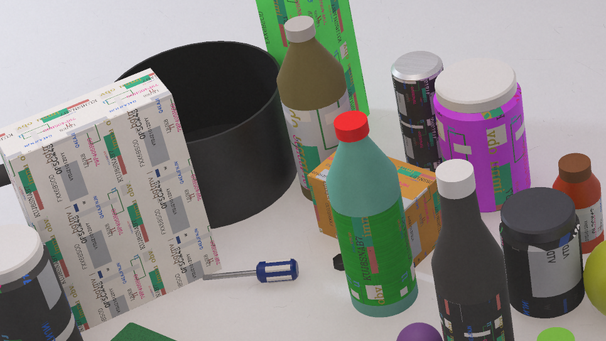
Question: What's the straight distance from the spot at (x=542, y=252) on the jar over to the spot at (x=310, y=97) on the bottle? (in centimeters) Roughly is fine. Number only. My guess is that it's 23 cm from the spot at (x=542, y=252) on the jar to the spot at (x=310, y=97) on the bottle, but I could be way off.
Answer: 30

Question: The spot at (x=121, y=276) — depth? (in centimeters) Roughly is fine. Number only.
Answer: 132

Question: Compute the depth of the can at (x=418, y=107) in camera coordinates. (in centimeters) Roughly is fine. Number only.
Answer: 137

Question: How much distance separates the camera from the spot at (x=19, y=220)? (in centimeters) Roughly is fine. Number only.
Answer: 151

